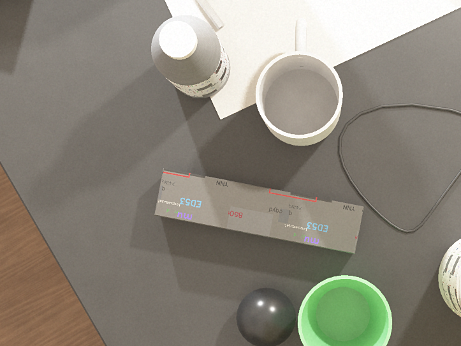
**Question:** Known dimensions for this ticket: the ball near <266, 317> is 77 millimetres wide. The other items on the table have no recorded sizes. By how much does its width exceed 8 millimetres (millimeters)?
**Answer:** That comes to 69 millimetres.

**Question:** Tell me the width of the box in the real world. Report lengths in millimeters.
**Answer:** 62 millimetres

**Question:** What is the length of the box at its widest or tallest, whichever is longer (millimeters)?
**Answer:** 266 millimetres end to end.

